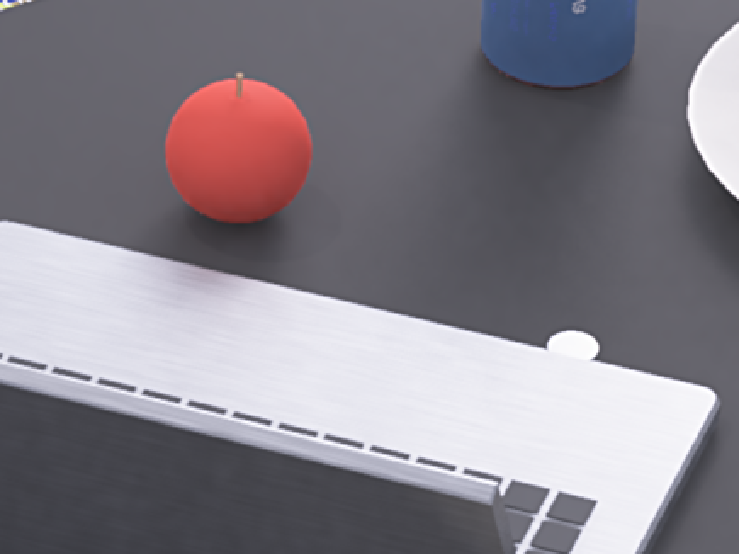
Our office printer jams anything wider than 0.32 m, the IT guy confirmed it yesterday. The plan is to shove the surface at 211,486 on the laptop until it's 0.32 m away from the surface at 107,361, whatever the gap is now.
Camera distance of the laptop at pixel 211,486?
Estimated at 1.98 m.
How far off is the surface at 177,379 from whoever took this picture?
The surface at 177,379 sits about 2.24 m away.
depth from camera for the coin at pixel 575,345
Estimated at 2.28 m.
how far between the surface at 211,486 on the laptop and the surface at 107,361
Straight line: 0.27 m.
